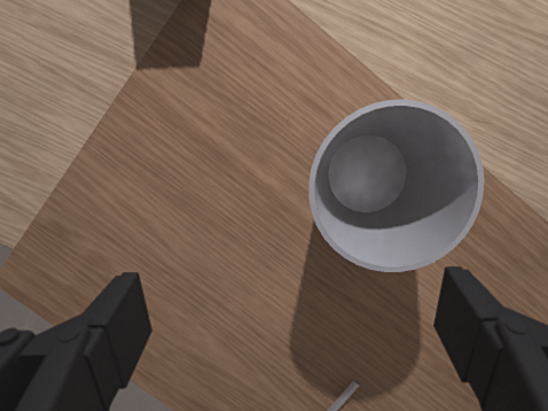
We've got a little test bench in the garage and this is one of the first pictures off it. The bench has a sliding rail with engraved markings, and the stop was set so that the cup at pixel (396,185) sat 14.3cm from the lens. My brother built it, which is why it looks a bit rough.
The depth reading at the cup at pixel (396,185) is 14.3cm.
